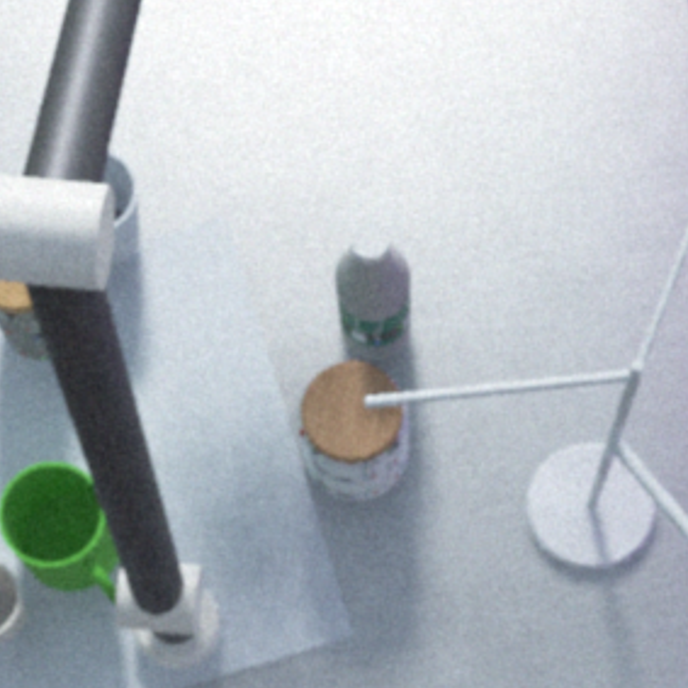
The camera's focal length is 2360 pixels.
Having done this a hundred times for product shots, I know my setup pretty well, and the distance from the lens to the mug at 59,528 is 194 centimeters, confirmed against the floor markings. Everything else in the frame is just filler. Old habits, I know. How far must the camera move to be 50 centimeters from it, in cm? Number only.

144

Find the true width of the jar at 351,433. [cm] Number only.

8

